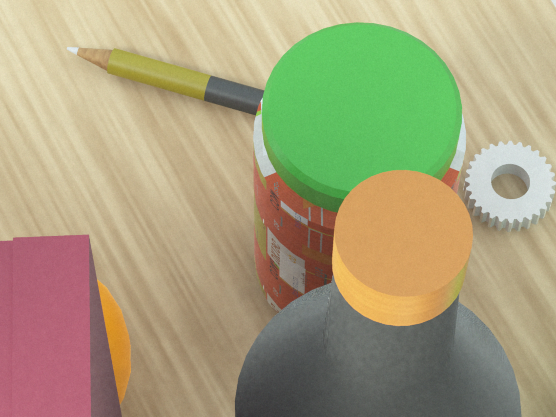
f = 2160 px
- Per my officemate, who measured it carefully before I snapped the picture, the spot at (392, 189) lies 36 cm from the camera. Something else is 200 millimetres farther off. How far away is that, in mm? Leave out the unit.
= 560
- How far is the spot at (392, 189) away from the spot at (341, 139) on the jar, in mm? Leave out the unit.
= 155
